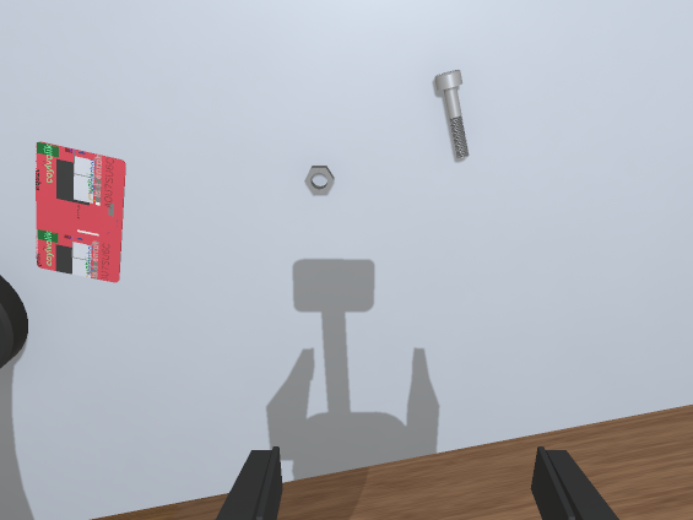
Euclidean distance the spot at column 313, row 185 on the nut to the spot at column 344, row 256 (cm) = 5.4
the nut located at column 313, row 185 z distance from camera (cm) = 31.7
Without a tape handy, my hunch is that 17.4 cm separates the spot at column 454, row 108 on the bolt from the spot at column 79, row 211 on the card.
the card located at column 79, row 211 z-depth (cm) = 33.2
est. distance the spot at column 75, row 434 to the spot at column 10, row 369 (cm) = 7
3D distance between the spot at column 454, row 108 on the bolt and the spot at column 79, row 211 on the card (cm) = 24.6
